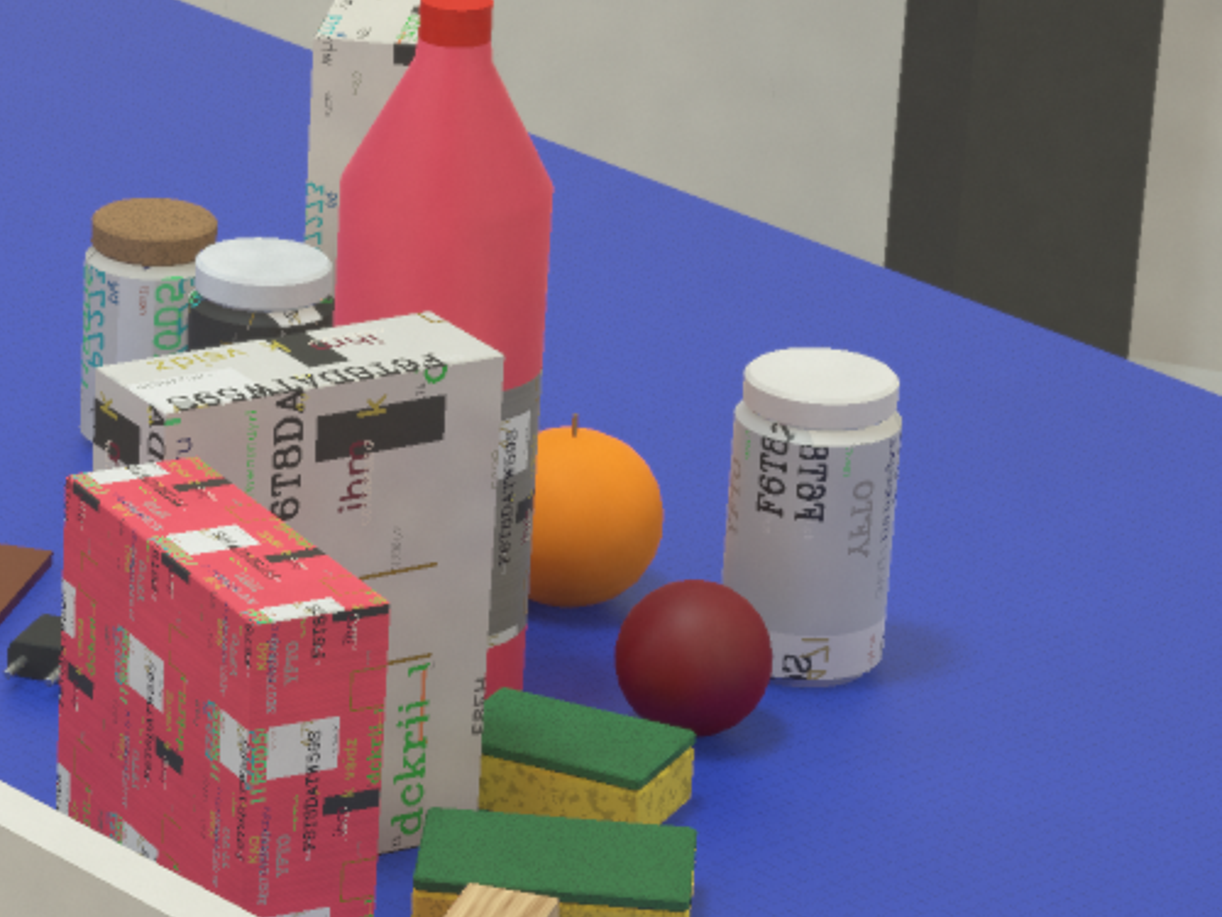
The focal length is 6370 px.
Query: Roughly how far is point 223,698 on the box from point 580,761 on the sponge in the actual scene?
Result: 0.33 m.
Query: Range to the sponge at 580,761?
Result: 2.6 m.
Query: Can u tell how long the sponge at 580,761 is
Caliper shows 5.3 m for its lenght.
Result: That 5.3 m doesn't fit this picture. I'd estimate 0.09 m.
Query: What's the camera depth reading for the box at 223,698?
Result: 2.3 m.
